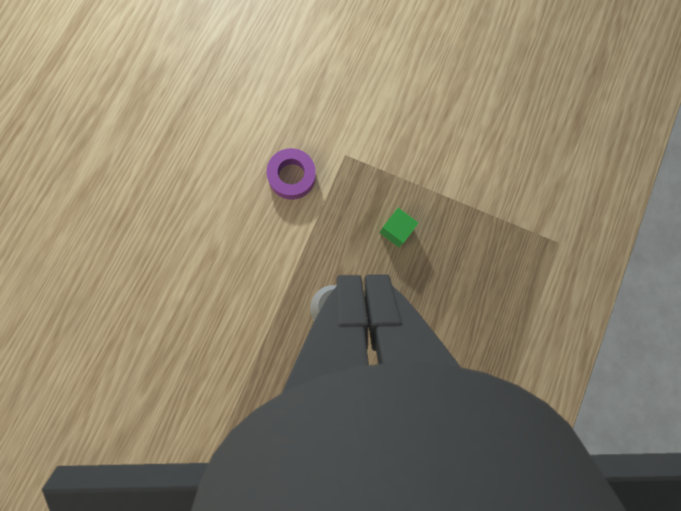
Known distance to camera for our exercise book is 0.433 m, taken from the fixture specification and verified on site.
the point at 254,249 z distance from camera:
0.548 m.
